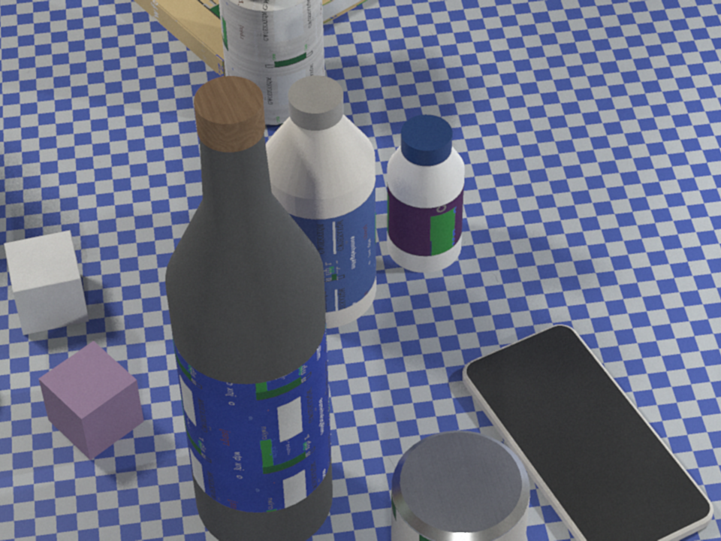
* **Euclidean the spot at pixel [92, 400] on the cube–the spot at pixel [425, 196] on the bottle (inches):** 8.9
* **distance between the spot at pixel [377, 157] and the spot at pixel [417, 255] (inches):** 4.1
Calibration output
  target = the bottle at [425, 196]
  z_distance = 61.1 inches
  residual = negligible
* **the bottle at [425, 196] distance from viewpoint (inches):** 61.1
